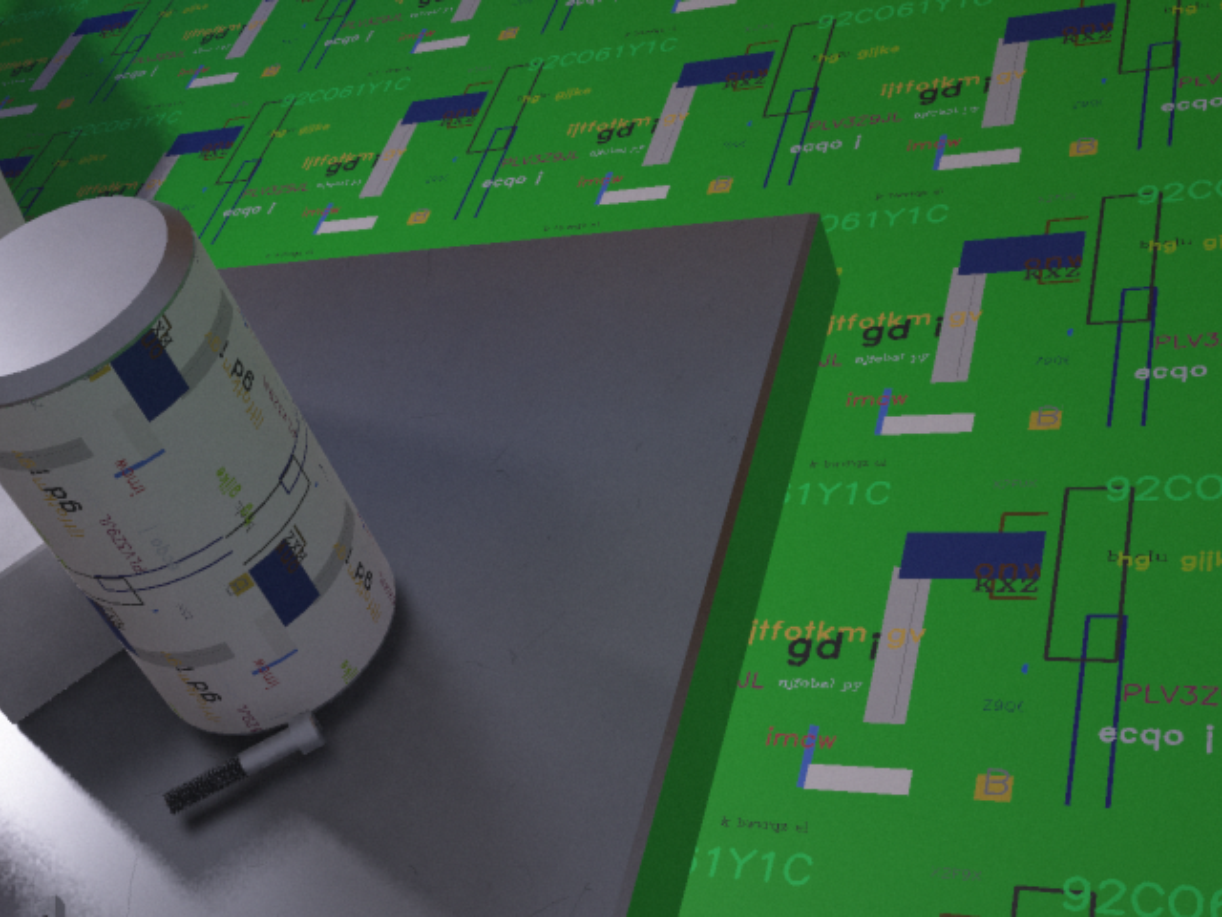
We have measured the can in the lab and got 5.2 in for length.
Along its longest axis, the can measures 5.2 in.
